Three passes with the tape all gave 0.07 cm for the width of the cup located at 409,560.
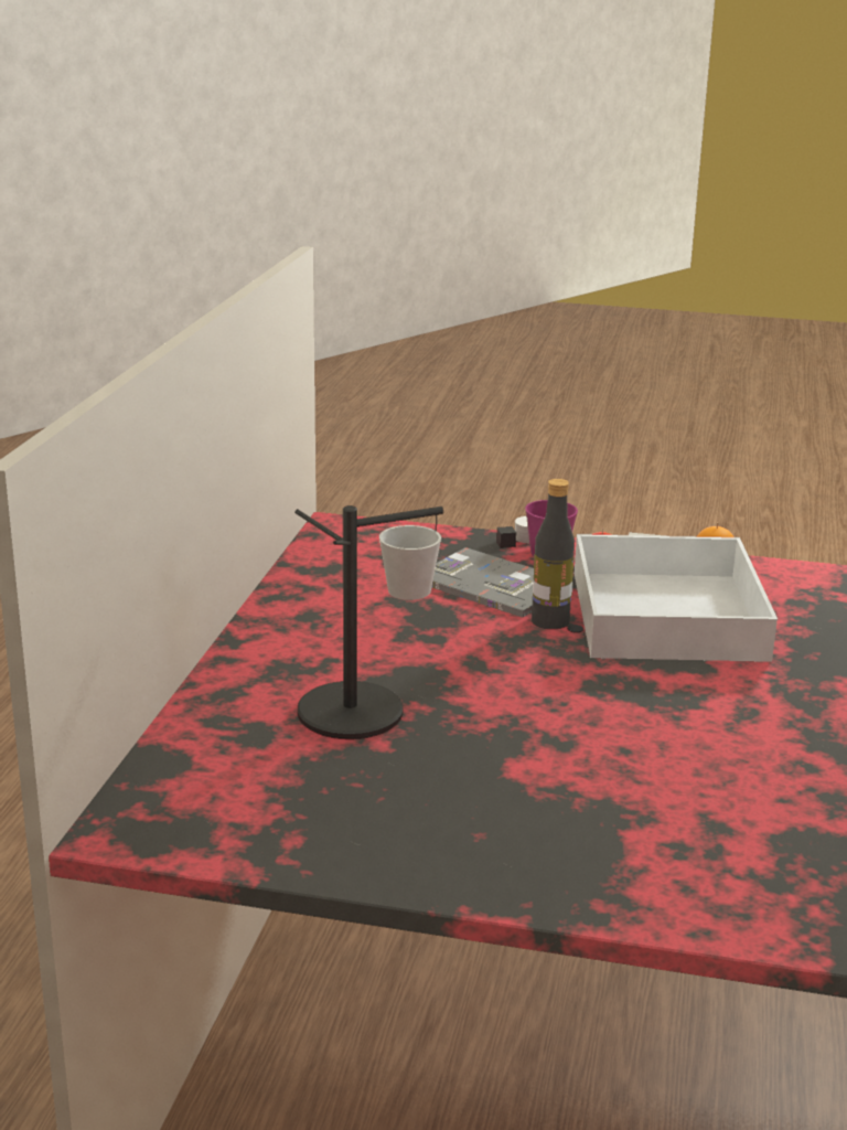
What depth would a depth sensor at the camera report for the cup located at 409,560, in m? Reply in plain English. Roughly 1.95 metres from the viewpoint.
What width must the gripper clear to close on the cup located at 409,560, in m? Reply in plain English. About 0.07 metres, going by the photo. Is 0.07 cm a typo?
